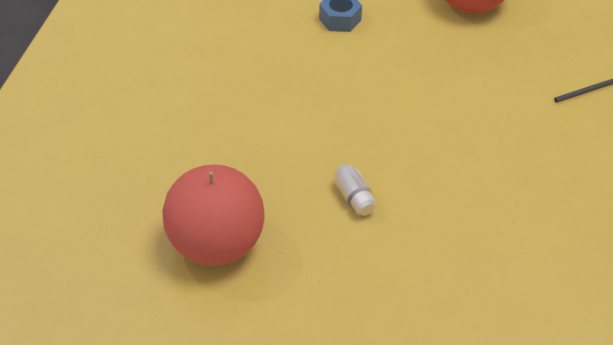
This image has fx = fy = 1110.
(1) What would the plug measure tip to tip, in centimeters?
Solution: about 4.2 cm
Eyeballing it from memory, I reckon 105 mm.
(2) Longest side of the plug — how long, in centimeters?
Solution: about 4.2 cm
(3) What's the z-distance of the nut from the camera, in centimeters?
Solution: about 94.2 cm
